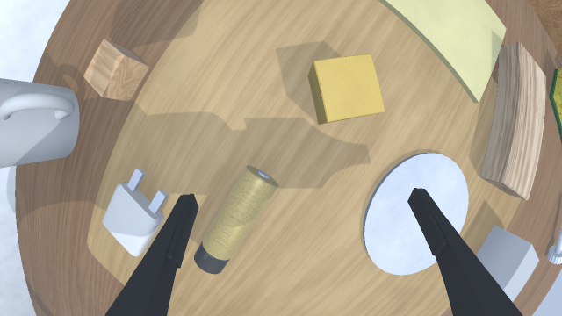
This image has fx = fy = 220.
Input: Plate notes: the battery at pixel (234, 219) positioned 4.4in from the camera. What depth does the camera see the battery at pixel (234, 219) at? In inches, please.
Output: Along the camera's viewing axis, the battery at pixel (234, 219) is 4.4in out.
